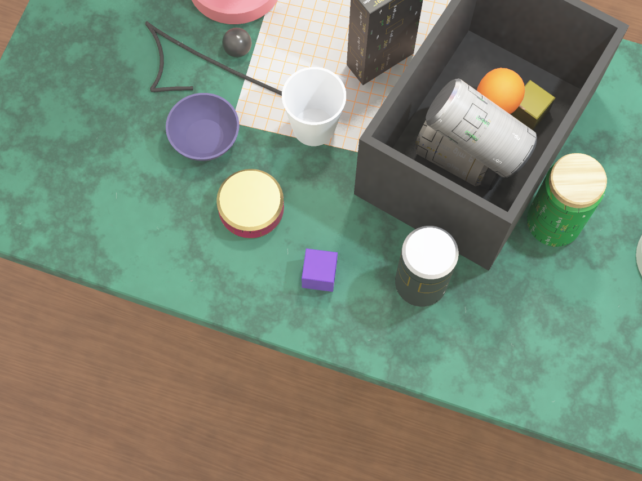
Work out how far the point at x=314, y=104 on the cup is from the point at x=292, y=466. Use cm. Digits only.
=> 85
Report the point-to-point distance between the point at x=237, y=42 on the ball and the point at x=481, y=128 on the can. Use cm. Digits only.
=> 38
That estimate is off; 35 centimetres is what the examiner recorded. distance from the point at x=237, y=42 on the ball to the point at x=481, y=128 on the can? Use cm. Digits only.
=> 35
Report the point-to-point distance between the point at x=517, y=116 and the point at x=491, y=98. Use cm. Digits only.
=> 9
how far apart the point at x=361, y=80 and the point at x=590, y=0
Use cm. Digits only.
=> 103
